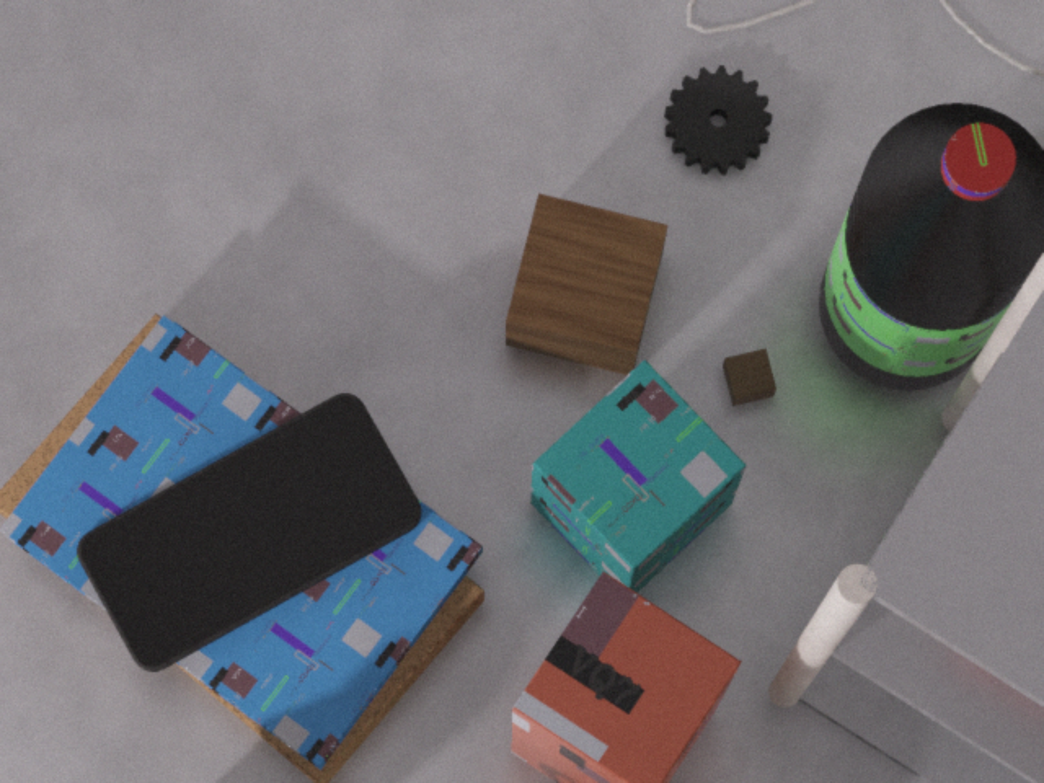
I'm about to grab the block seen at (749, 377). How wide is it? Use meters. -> 0.02 m
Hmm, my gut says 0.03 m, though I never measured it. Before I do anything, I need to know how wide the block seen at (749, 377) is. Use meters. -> 0.02 m
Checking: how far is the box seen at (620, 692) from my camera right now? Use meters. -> 1.73 m
